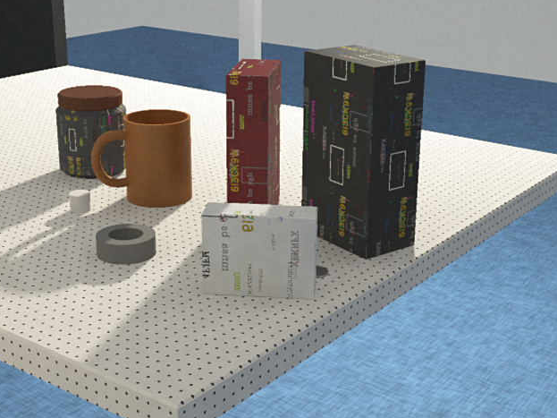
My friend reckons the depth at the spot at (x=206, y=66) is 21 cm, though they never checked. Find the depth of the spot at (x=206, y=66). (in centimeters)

roughly 566.8 cm

